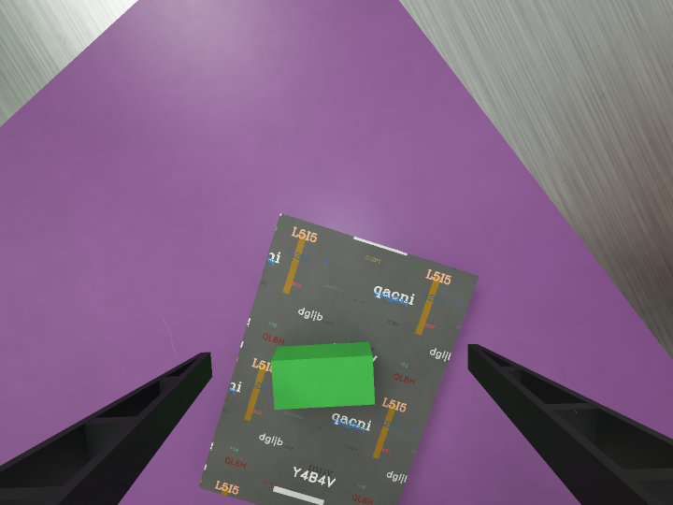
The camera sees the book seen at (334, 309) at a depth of 0.181 m.
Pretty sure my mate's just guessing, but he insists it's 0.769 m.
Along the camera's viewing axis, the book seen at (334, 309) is 0.181 m out.
